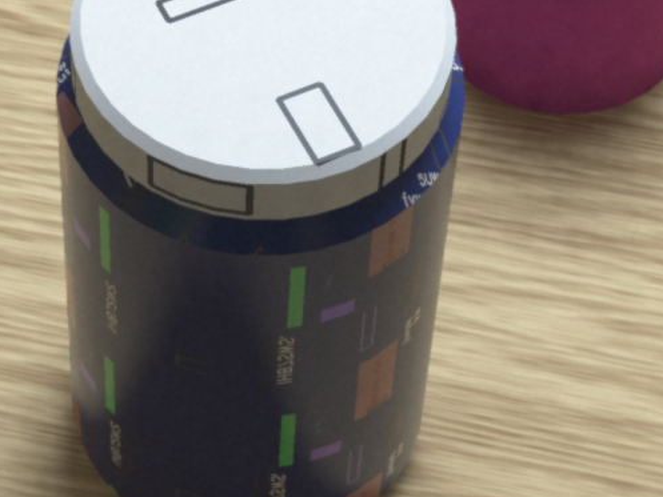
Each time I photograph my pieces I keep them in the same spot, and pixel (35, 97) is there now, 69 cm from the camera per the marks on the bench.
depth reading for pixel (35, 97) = 69 cm.
